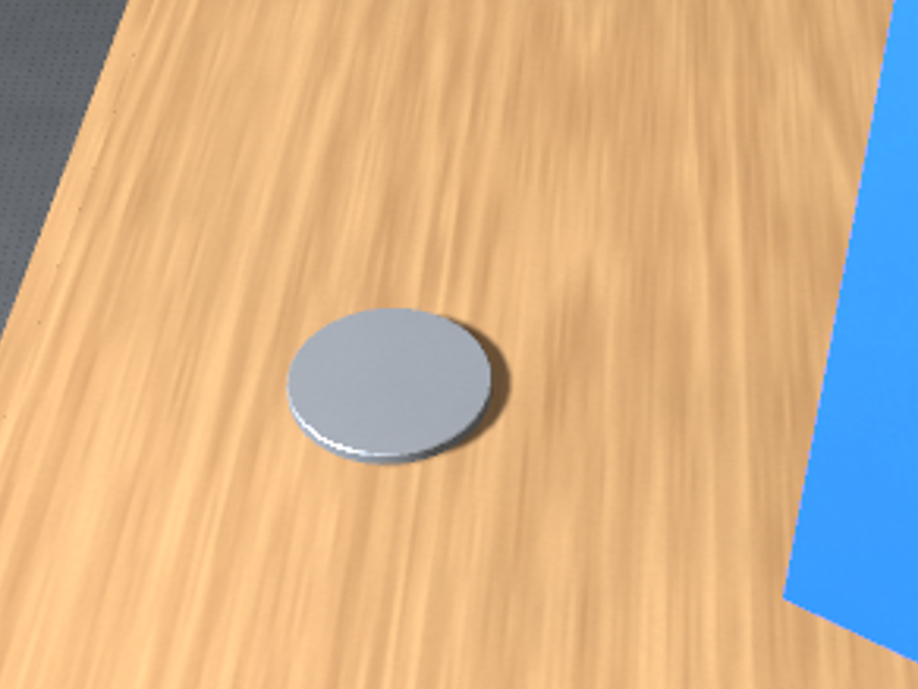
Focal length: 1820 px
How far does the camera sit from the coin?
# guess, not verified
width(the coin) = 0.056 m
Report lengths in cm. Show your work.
Physical size ≈ 2.5 cm
Endpoints: (287, 386), (492, 386)
Size in the image = 492 - 287 = 205 px
Distance from the camera = focal length × physical size / size in the image = 1820 × 2.5 / 205 = 22.2 cm
